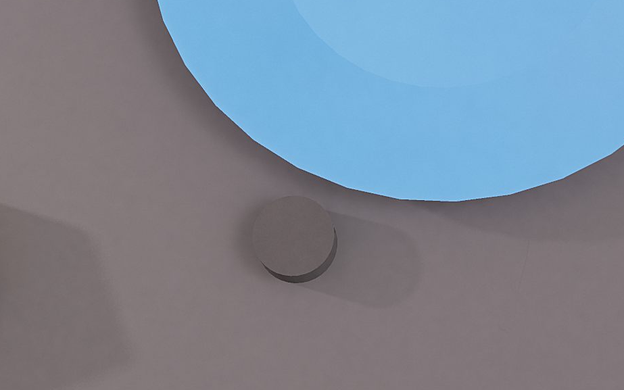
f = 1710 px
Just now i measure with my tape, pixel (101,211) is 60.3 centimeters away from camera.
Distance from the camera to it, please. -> 60.3 centimeters
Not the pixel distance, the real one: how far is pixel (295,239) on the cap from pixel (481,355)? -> approx. 7.4 centimeters
